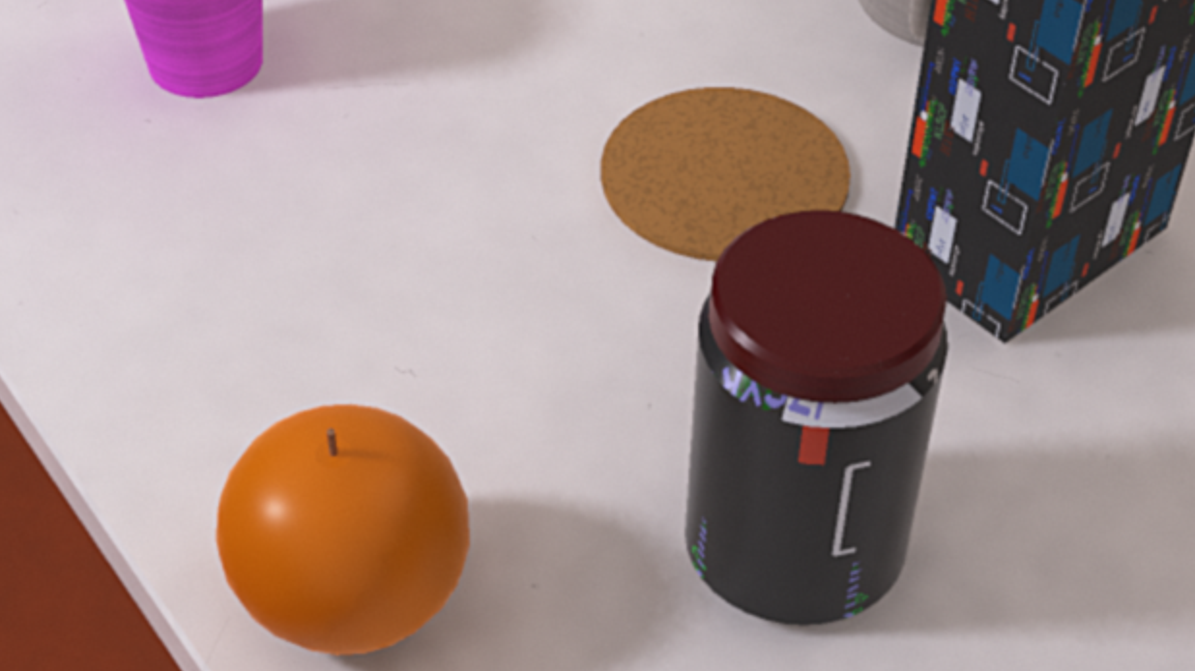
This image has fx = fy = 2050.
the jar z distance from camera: 591 mm
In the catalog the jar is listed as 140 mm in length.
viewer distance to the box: 687 mm
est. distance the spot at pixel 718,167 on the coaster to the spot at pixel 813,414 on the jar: 253 mm
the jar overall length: 140 mm
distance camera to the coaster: 843 mm
